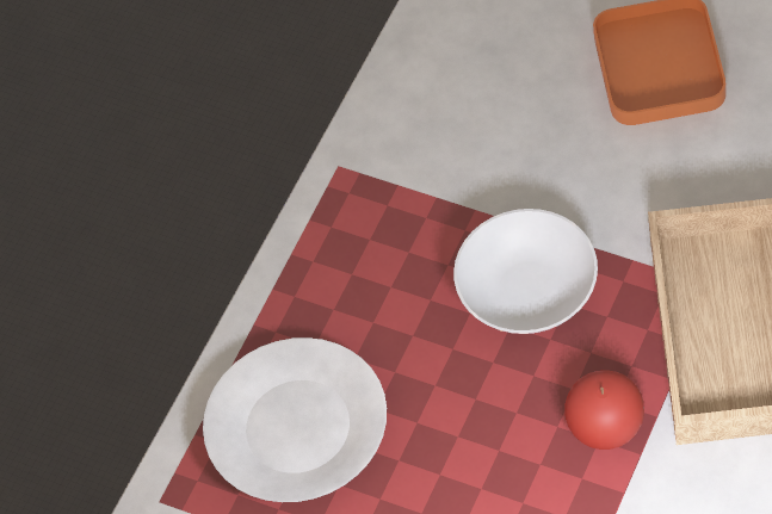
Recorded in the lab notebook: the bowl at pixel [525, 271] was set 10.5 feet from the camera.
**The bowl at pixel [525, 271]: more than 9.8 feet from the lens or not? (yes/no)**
yes

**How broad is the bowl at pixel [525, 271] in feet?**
roughly 0.6 feet

